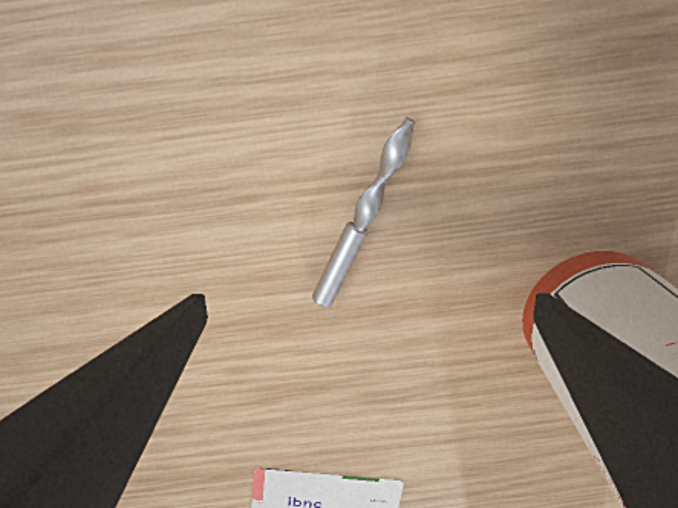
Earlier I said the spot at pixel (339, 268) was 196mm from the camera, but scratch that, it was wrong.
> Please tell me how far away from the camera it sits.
217mm
